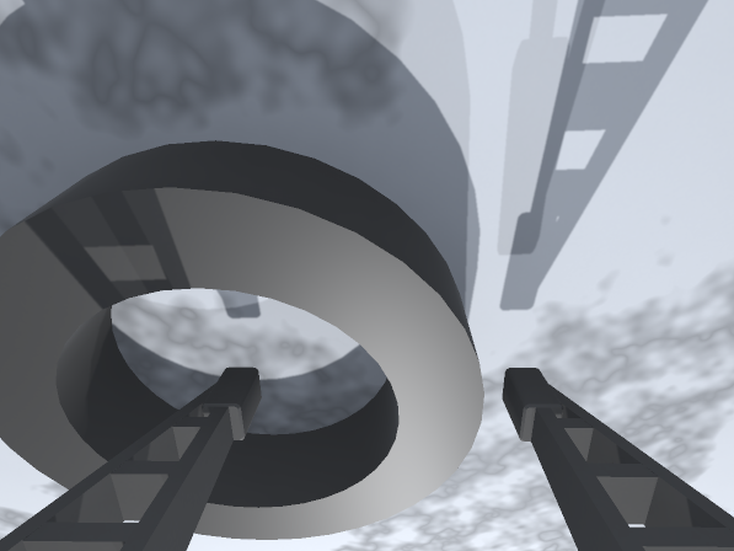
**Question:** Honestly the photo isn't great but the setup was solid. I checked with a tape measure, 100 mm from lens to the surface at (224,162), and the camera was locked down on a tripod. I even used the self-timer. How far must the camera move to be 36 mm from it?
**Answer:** 64 mm.

